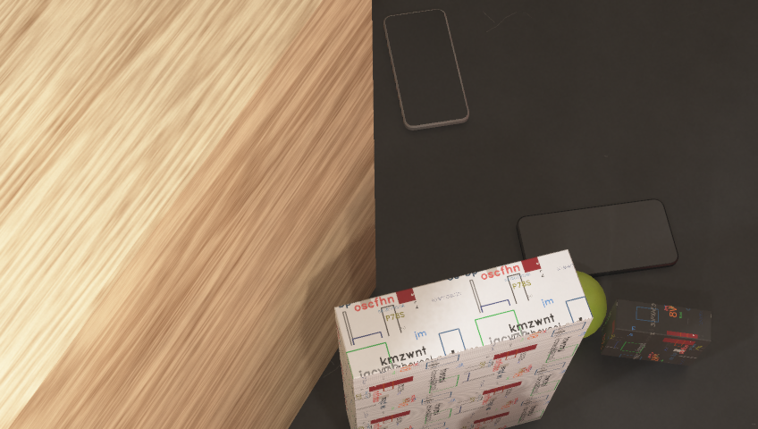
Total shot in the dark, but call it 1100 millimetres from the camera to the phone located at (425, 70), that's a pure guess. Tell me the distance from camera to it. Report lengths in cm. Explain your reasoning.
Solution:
Real size ≈ 7.2 cm
Edge pixels: (394, 75), (456, 62)
Size in the image = sqrt((456 - 394)^2 + (75 - 62)^2) = 63 px
Focal length ≈ 1060 px
Distance from the camera = focal length * real size / size in the image = 1060 * 7.2 / 63 = 121.1 cm
